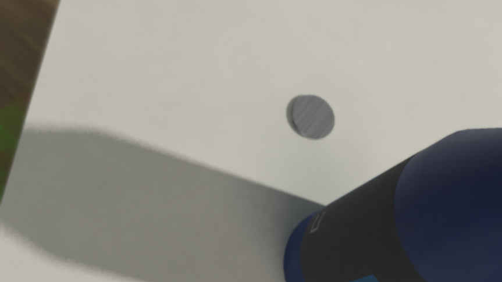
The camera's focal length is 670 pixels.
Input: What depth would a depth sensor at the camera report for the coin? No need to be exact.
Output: 26 centimetres
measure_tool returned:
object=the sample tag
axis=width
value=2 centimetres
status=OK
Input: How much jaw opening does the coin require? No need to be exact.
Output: 2 centimetres
